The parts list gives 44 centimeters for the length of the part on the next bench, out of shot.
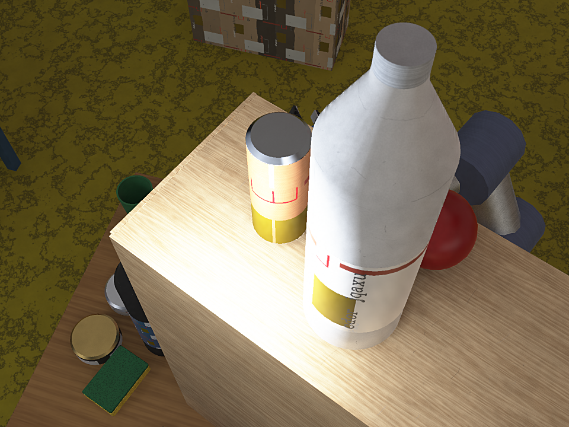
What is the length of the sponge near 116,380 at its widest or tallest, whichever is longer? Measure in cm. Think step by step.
Distance from the camera: about 111.2 cm
Edges: (97, 404), (135, 355)
Size in the image = sqrt((135 - 97)^2 + (404 - 355)^2) = 62 px
Focal length: about 660 px
Real size = distance from the camera * size in the image / focal length = 111.2 * 62 / 660 = 10.4 cm
